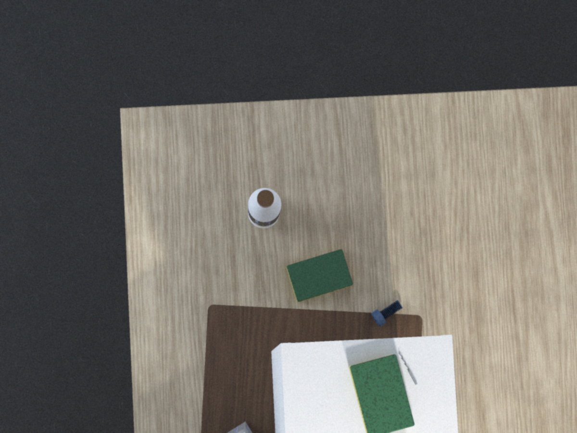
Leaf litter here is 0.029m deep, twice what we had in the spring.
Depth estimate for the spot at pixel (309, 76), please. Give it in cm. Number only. 376
